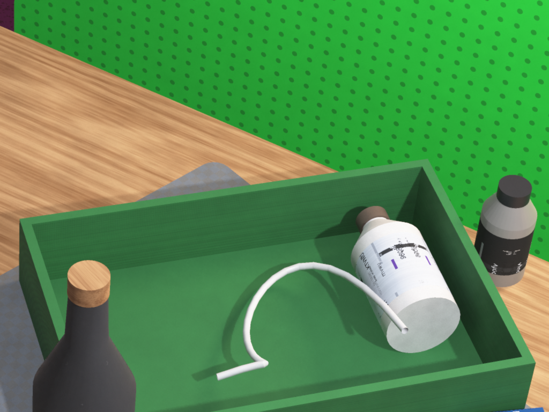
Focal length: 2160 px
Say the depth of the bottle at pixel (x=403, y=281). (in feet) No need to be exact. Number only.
6

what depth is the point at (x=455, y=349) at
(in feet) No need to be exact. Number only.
6

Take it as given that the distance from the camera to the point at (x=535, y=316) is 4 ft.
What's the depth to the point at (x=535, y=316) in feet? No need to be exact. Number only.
4

